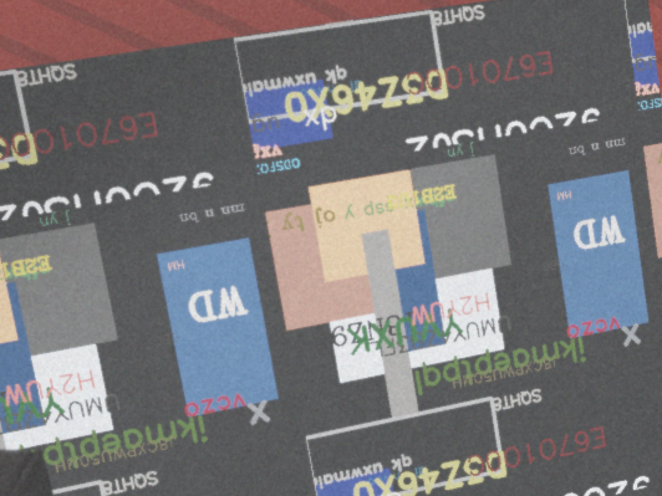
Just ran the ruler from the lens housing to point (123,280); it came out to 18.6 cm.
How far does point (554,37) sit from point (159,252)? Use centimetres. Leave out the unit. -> 12.8
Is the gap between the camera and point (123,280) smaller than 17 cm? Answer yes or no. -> No.
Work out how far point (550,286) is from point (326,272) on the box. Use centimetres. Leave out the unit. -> 6.7
